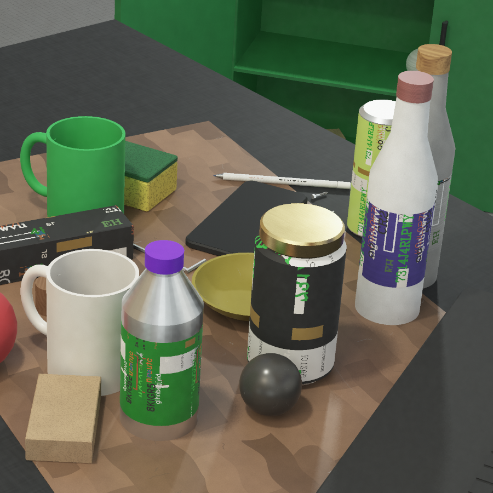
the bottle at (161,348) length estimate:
16.5 cm.
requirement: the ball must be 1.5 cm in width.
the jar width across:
7.4 cm.
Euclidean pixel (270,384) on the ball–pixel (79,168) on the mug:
33.7 cm.
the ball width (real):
5 cm.
